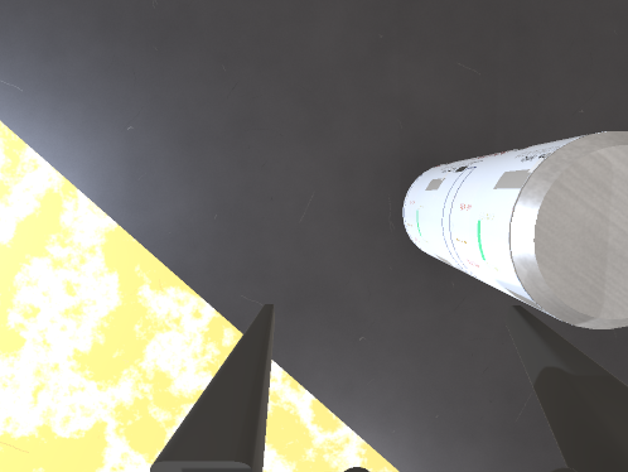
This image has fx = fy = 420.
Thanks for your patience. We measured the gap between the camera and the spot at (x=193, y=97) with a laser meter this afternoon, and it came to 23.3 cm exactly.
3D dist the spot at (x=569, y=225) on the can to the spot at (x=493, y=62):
16 cm
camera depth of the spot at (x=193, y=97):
23.3 cm
